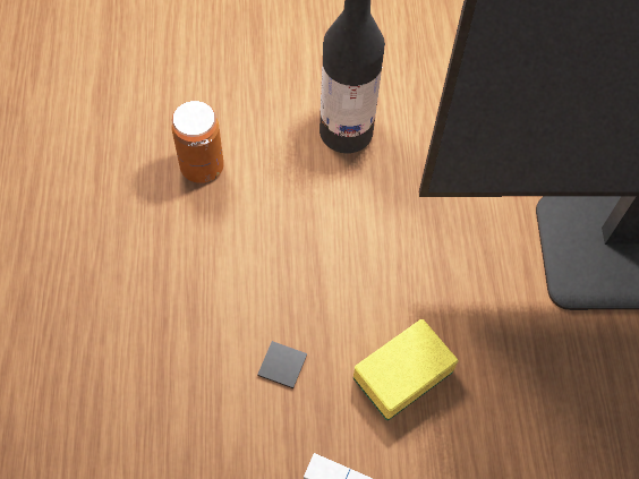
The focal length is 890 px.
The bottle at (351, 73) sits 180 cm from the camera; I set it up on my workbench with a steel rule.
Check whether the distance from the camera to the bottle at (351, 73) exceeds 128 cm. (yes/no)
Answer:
yes
